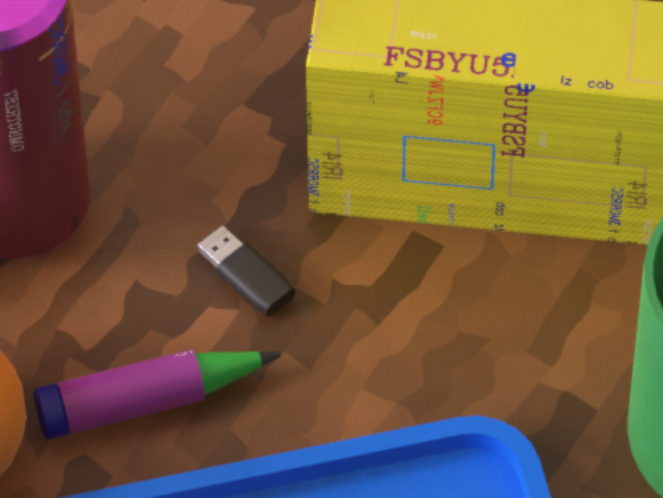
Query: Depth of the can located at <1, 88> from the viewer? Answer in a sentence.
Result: The can located at <1, 88> sits about 1.38 m away.
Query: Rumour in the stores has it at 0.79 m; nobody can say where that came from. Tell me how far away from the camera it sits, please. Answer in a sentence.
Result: Its depth is about 1.38 m.
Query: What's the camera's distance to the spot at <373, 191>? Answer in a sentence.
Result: The depth is 1.46 m.
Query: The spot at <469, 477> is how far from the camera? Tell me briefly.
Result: About 1.41 m.
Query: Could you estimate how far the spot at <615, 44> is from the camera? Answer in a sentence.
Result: The spot at <615, 44> sits about 1.4 m away.
